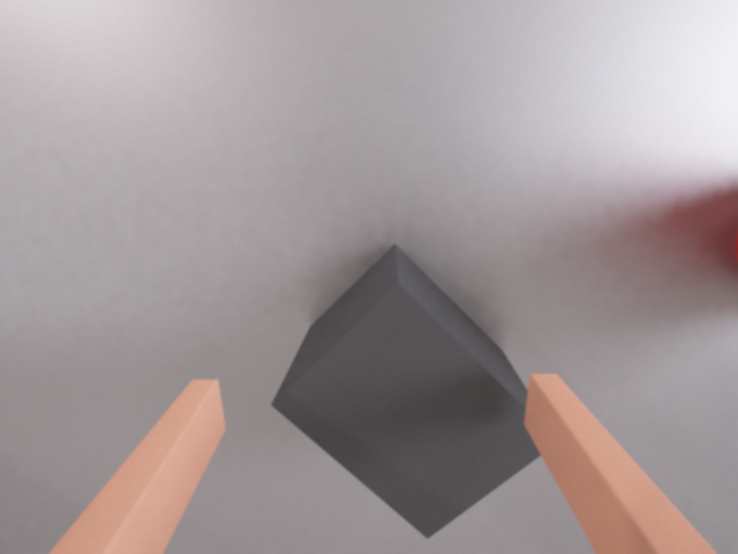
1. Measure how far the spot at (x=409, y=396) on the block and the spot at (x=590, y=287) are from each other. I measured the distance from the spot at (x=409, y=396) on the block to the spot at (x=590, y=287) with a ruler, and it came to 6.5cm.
6.5cm
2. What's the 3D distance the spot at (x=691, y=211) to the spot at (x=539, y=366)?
5.5cm
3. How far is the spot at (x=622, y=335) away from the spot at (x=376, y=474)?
7.9cm
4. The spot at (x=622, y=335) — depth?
11.2cm
